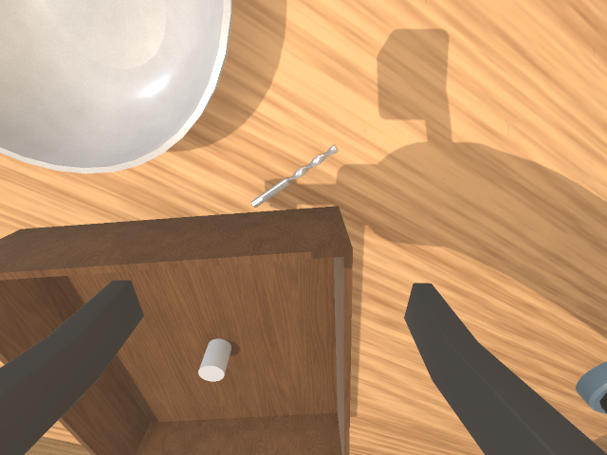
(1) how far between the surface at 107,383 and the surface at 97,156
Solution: about 27.5 centimeters
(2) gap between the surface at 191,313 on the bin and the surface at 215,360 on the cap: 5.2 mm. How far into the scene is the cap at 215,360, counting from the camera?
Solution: about 25.5 centimeters
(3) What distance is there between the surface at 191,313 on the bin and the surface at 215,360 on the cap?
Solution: Roughly 5.2 centimeters. The 5.2 mm figure must have the wrong number or unit.
